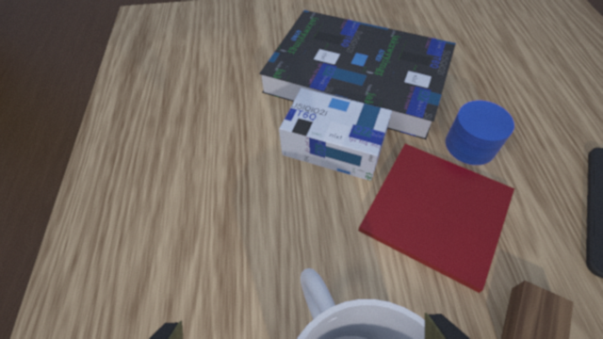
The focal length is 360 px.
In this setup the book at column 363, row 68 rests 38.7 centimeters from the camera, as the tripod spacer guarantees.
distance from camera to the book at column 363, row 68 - 38.7 centimeters
